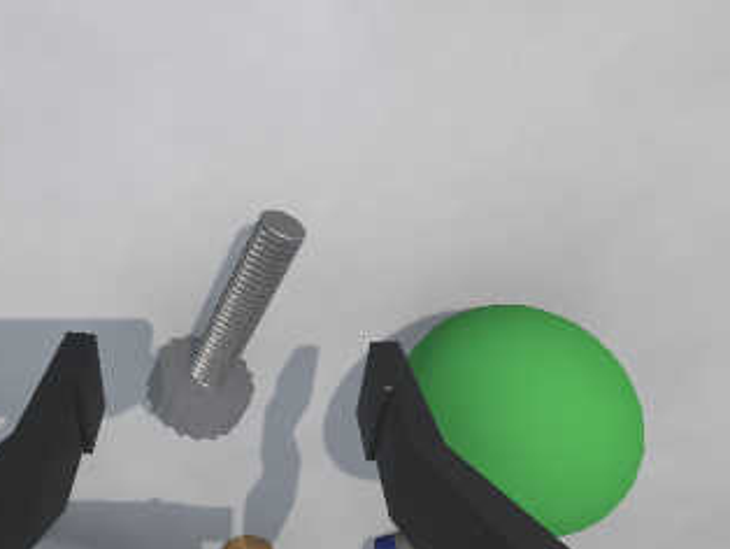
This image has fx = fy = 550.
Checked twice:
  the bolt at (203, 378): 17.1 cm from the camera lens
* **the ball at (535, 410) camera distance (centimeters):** 15.2
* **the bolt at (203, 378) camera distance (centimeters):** 17.1
